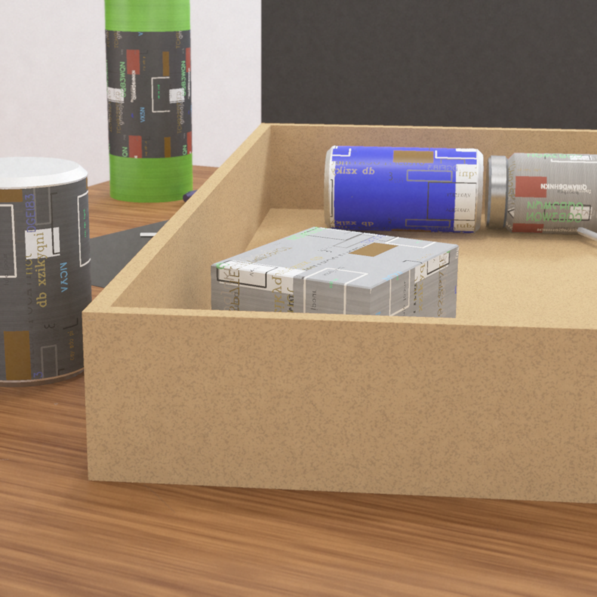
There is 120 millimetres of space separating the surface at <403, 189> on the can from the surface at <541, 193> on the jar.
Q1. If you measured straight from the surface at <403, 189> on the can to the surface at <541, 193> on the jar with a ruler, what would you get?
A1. 120 millimetres

